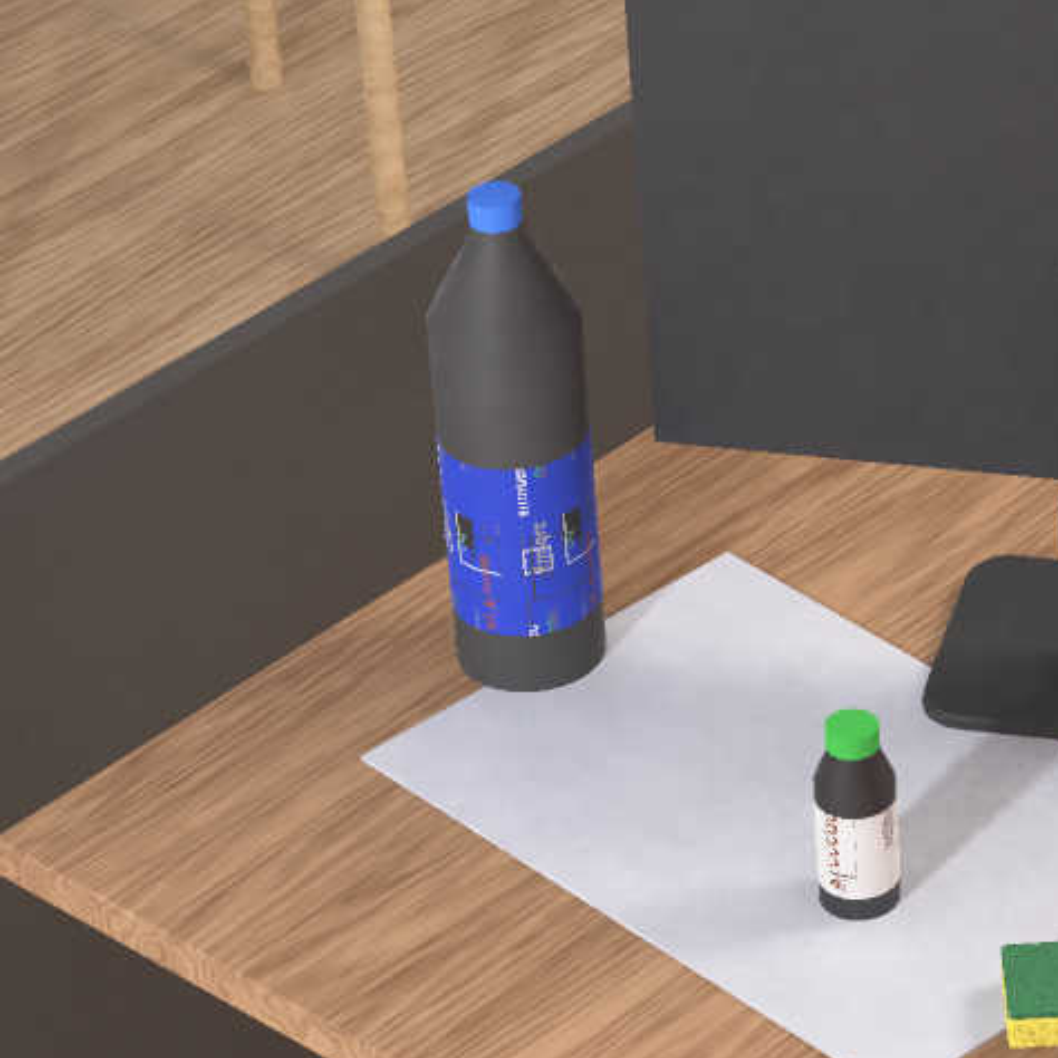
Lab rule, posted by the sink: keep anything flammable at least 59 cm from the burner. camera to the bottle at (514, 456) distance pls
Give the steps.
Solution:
True span ≈ 8.6 cm
Opposite edges: (438, 442), (589, 430)
Span in the image = √((589 - 438)² + (442 - 430)²) = 151 px
Focal length ≈ 6110 px
Depth = focal length × true span / span in the image = 6110 × 8.6 / 151 = 348.0 cm
